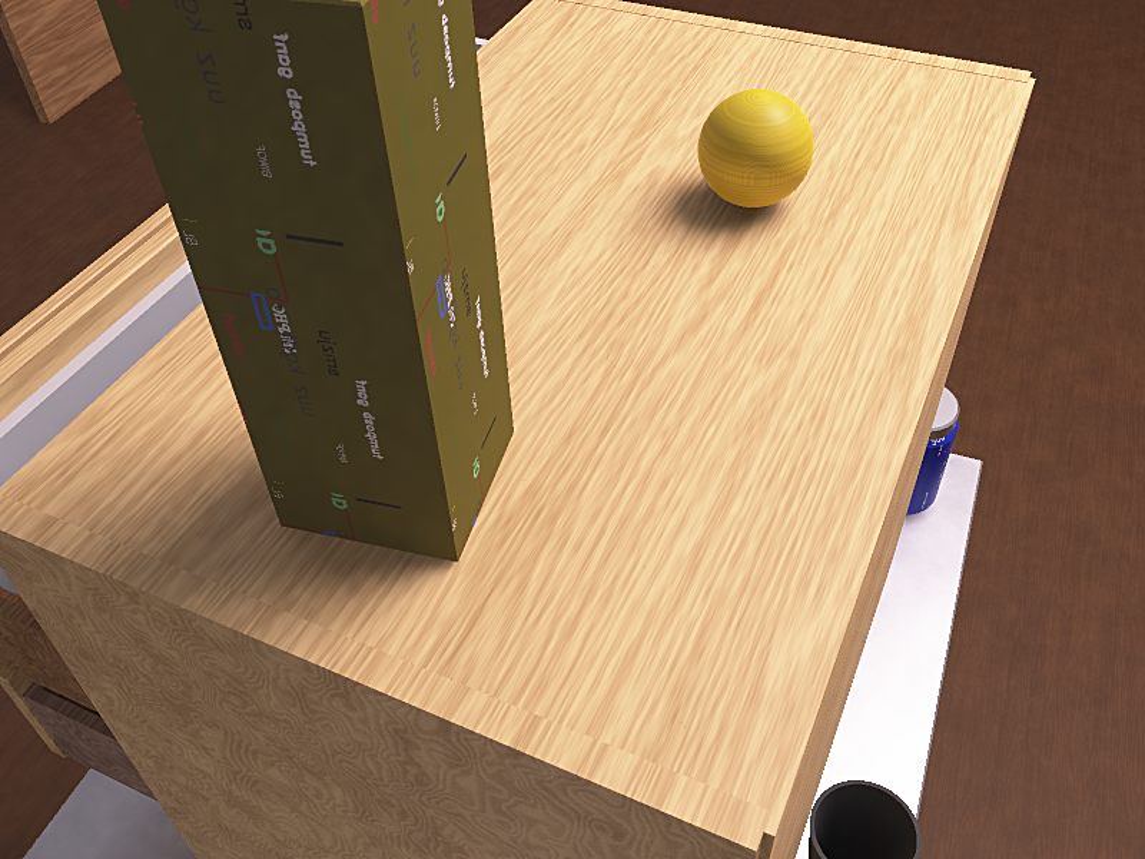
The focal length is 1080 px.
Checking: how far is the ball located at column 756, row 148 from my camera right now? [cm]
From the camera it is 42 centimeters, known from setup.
42 centimetres
